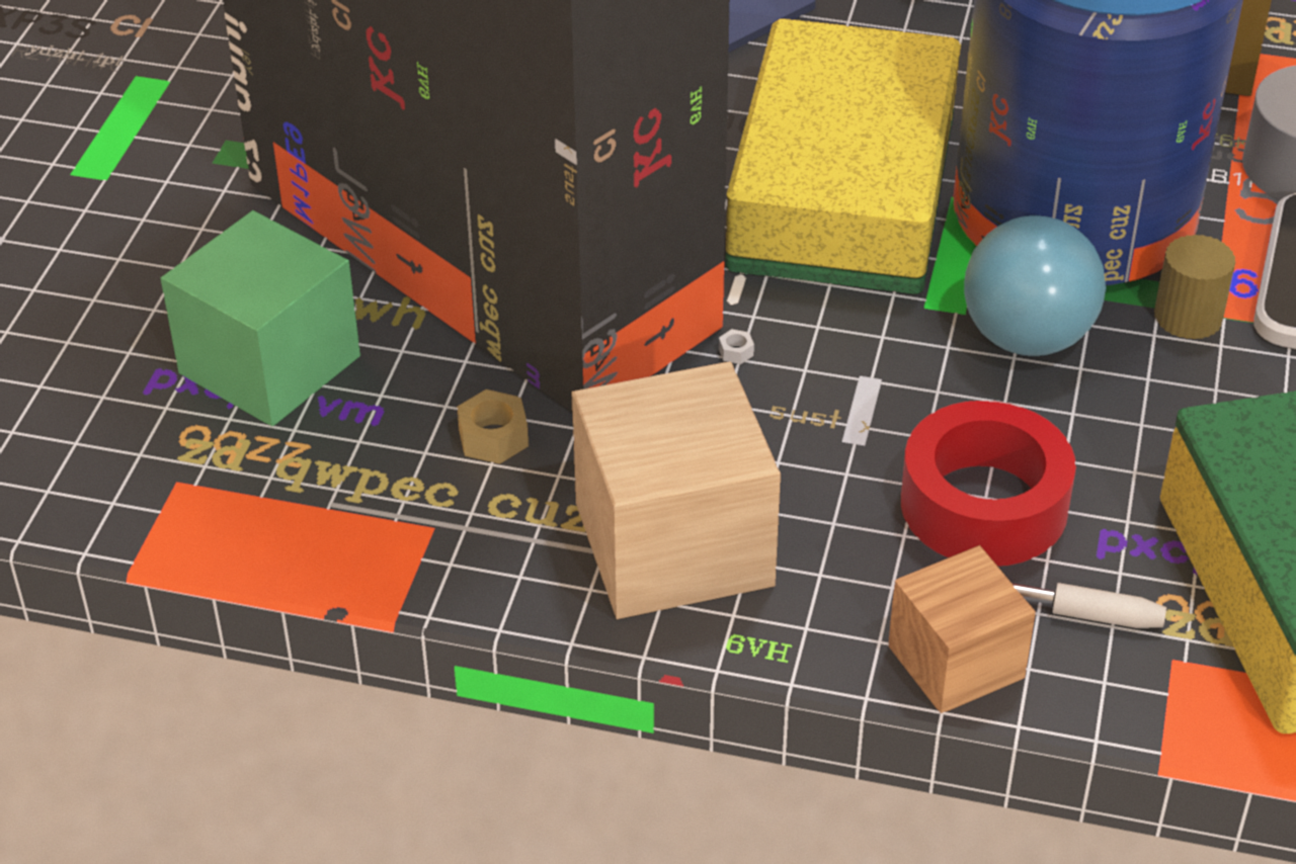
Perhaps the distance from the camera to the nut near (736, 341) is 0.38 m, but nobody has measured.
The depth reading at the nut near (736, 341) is 0.756 m.
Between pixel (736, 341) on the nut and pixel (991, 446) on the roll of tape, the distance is 0.091 m.
